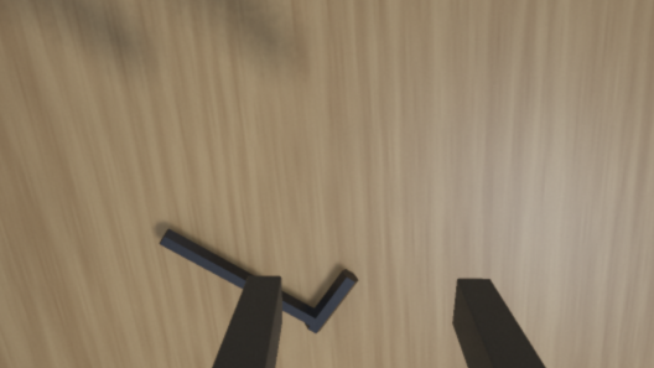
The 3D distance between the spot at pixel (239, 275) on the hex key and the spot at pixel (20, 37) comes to 0.132 m.
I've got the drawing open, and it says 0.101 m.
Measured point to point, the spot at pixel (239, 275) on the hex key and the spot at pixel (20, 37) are 0.101 m apart.
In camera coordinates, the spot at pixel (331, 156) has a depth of 0.181 m.
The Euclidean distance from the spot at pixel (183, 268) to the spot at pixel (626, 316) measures 0.164 m.
